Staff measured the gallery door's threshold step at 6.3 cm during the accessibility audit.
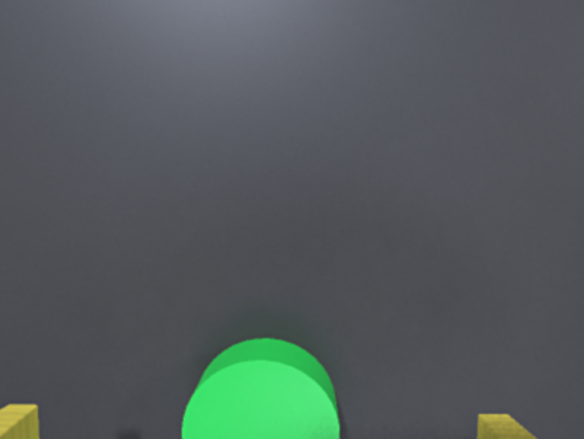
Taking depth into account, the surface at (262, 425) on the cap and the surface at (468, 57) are 11.7 cm apart.
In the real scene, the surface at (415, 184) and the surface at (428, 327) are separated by 4.3 cm, point to point.
